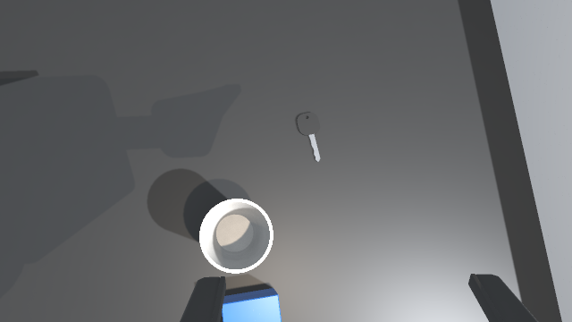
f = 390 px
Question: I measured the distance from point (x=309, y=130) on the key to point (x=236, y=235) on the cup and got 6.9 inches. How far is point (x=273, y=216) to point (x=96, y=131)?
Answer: 10 inches.

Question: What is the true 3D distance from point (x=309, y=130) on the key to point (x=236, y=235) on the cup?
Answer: 6.9 inches.

